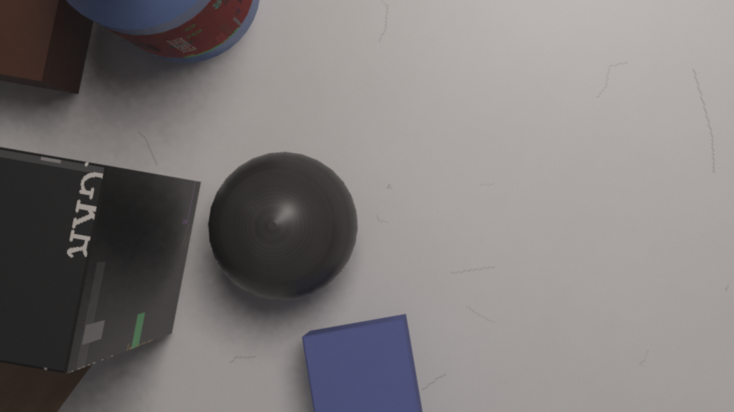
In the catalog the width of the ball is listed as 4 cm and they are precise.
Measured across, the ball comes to 4 cm.
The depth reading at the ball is 32 cm.
